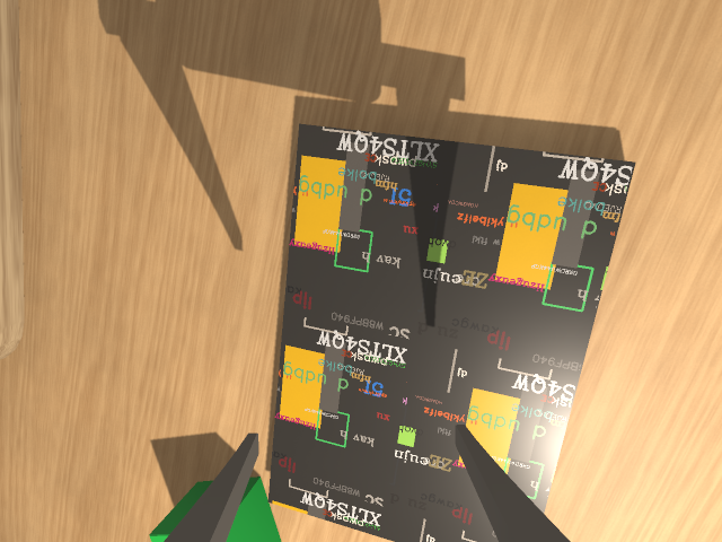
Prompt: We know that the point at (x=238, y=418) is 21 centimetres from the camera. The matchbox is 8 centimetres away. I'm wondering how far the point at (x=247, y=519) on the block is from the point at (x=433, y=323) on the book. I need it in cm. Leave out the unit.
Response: 12

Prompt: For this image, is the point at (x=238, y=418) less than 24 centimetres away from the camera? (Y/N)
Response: Y

